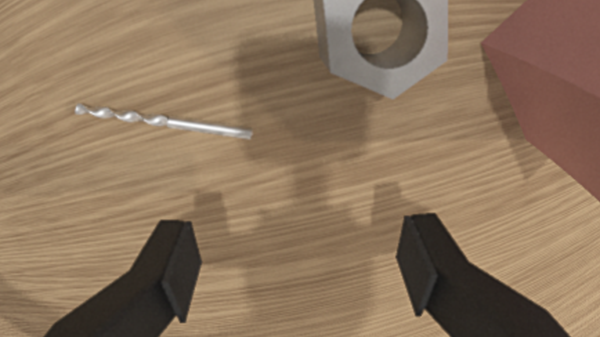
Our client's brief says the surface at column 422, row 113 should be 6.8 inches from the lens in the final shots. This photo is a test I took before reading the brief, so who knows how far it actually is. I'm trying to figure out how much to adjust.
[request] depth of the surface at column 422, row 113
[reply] 4.9 inches
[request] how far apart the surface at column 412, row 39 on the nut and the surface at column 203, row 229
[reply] 4.6 inches
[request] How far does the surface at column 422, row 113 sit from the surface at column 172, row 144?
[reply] 3.9 inches
